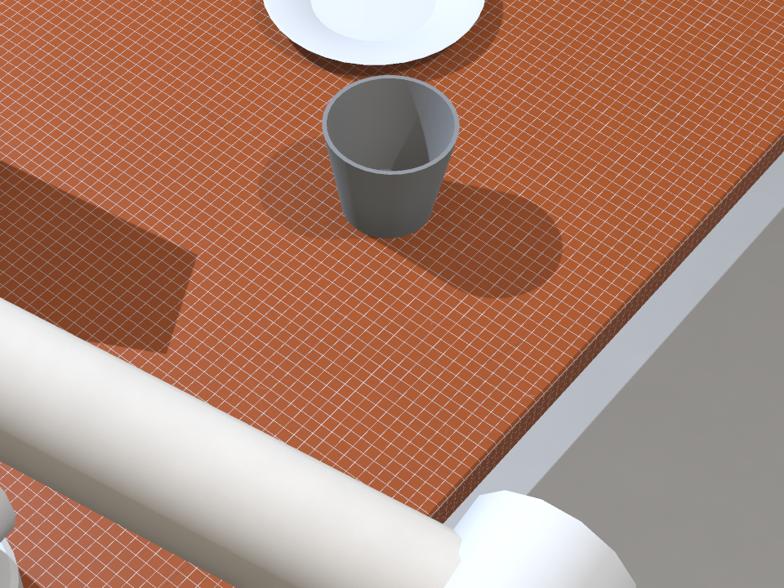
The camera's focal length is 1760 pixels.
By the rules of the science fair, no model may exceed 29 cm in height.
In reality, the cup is 8 cm wide.
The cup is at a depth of 120 cm.
